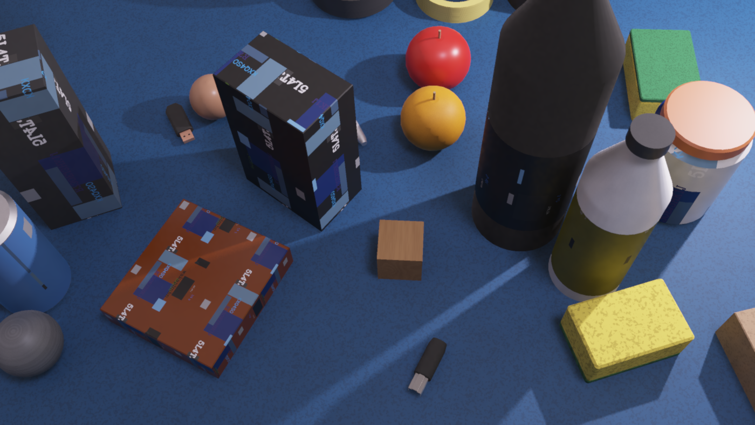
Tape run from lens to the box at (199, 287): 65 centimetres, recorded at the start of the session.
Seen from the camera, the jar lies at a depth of 60.2 centimetres.
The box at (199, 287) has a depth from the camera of 65 centimetres.
